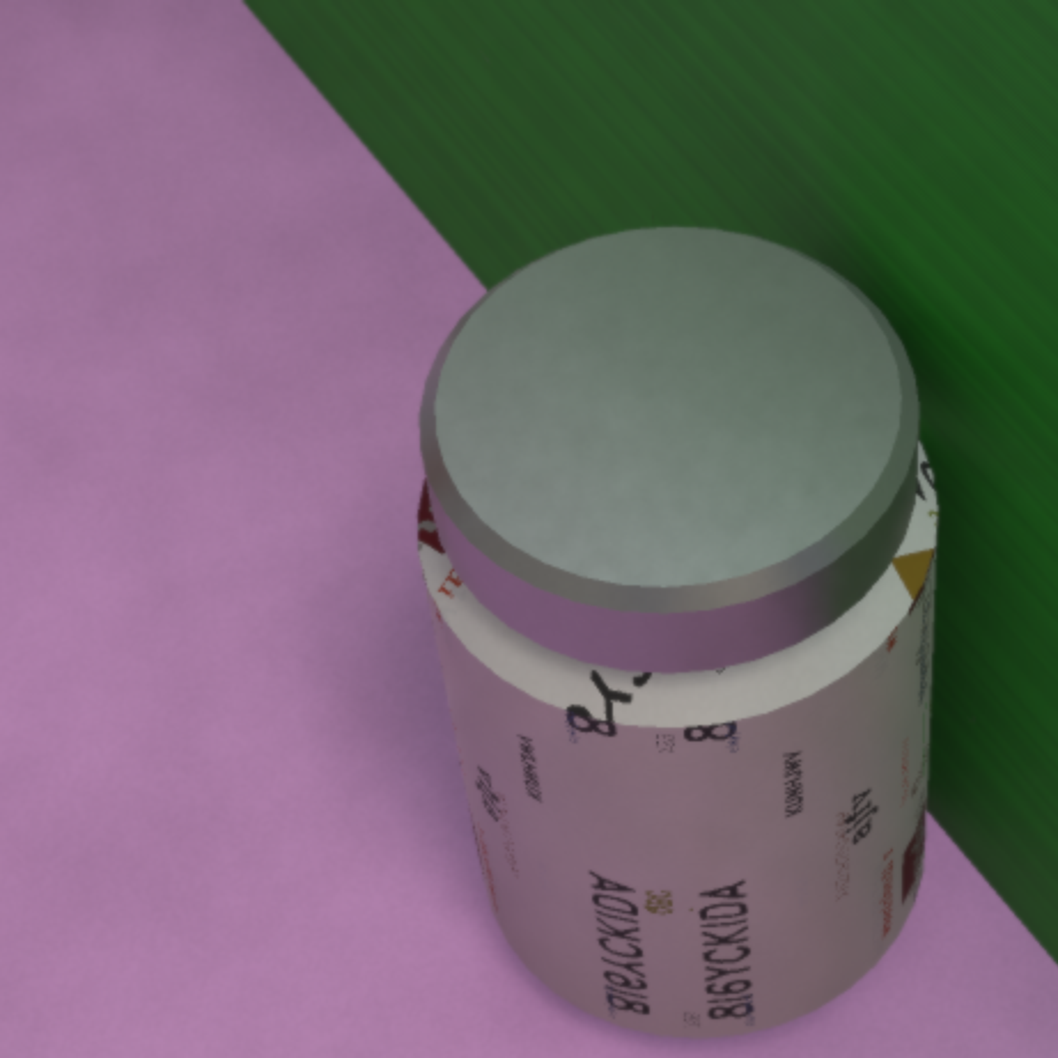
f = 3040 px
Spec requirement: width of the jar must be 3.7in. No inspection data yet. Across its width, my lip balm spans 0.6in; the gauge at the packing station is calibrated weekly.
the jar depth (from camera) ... 12.8in
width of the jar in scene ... 2.2in
